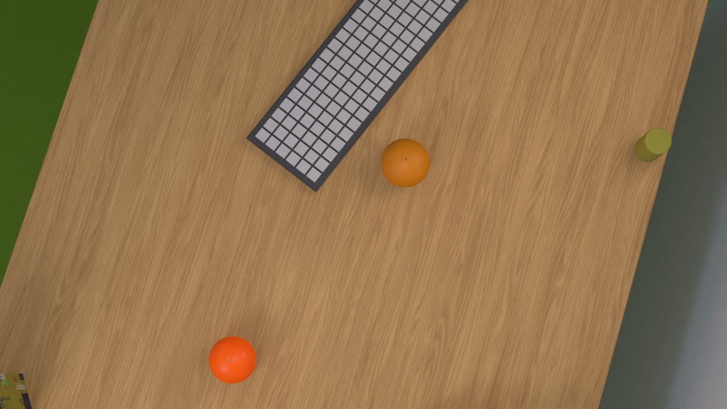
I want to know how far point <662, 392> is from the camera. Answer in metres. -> roughly 1.9 m
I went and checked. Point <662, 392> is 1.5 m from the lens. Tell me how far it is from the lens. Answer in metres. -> 1.5 m
